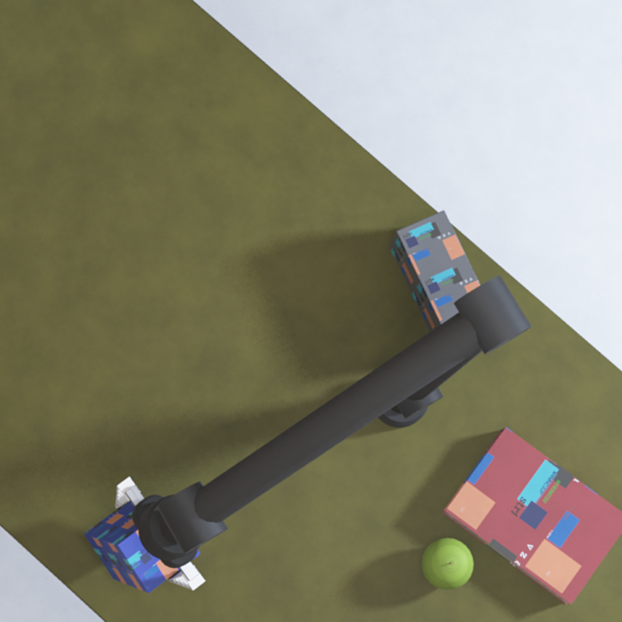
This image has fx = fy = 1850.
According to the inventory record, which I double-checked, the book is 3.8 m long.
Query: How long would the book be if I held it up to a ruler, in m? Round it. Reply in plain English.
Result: 3.8 m can't be right. It looks like about 0.2 m.
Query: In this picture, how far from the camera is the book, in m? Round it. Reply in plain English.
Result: The depth is 2.2 m.
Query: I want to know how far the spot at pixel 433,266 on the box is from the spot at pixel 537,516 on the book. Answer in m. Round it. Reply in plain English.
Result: I'd say 0.3 m.
